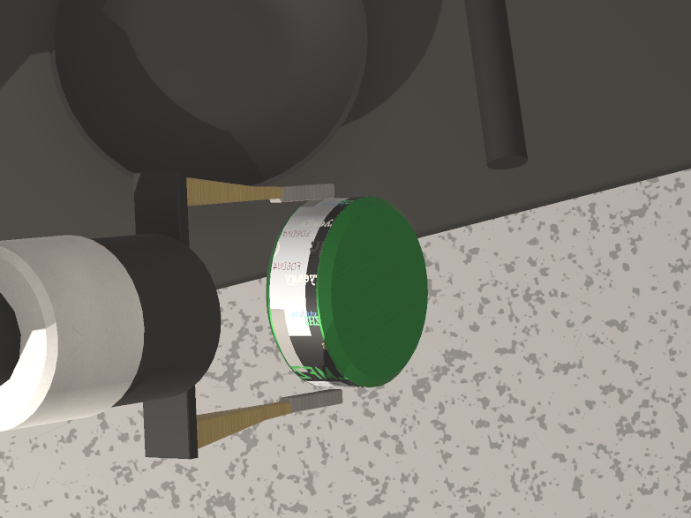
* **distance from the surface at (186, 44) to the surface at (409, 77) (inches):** 5.1
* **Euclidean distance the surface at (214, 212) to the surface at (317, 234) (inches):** 15.1
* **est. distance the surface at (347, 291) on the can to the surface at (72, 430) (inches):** 44.6
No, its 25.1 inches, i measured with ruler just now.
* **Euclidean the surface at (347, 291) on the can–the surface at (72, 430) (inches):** 25.1
